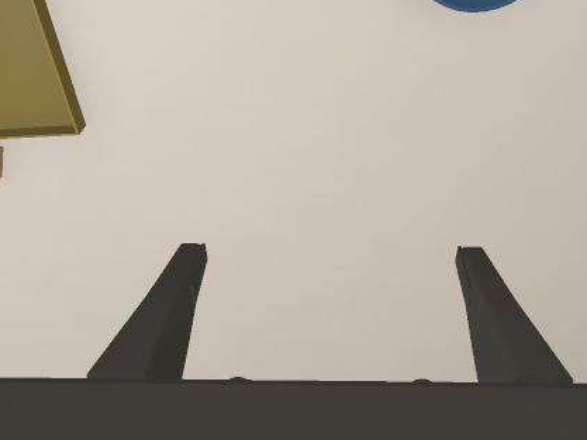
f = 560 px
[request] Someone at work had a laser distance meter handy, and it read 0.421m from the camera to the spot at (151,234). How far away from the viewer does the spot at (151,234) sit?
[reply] 0.421m.
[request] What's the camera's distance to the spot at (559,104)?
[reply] It's 0.344m away.
